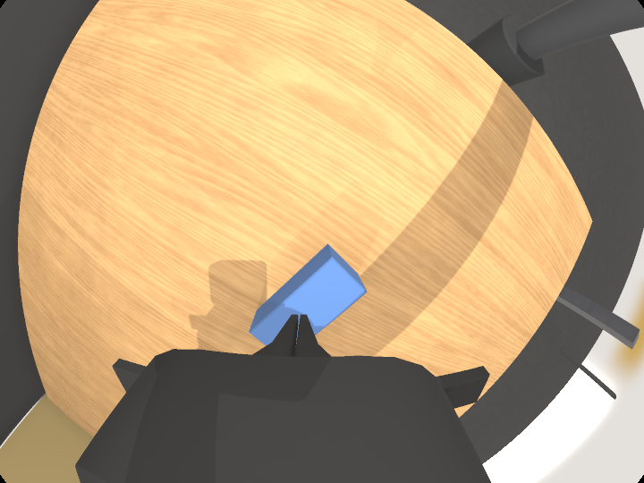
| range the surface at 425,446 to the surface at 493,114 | 300 millimeters |
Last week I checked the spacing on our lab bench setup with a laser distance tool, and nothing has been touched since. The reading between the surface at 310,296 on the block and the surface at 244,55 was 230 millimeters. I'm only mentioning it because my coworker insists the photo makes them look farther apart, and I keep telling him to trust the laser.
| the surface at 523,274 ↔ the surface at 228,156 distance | 382 millimeters |
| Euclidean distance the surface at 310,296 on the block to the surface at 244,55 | 230 millimeters |
